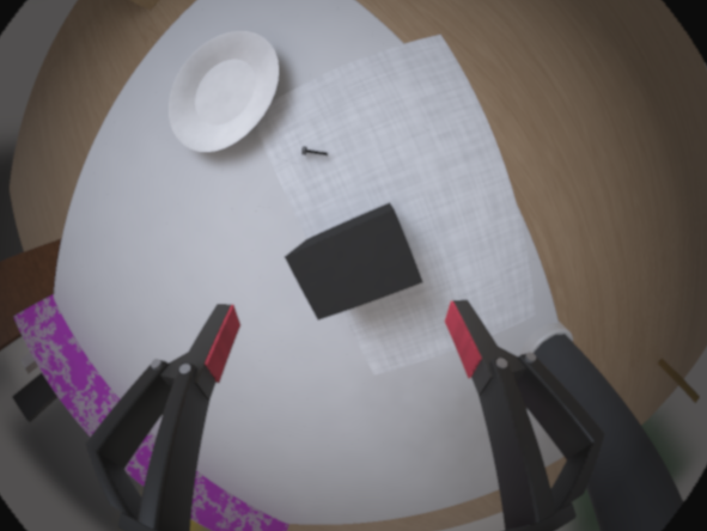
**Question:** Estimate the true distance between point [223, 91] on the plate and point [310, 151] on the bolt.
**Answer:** 14.1 cm

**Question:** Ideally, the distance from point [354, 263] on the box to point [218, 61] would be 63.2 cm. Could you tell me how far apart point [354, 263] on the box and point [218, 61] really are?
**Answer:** 29.6 cm

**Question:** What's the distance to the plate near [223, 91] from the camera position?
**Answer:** 22.6 cm

